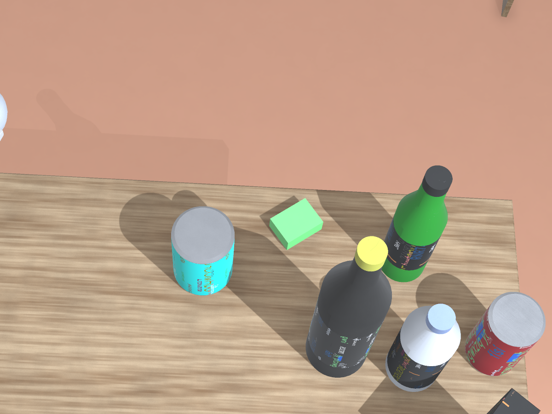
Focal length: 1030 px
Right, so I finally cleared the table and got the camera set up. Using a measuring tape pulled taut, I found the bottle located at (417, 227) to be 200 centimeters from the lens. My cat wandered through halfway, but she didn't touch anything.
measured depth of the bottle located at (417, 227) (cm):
200
